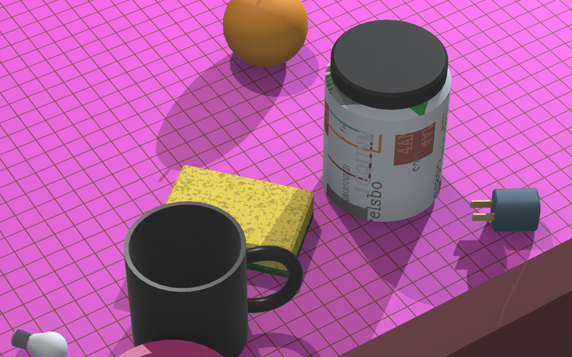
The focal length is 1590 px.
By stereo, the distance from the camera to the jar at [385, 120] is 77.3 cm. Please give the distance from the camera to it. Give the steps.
Depth ~ 77.3 cm (as stated)
Answer: 77.3 cm
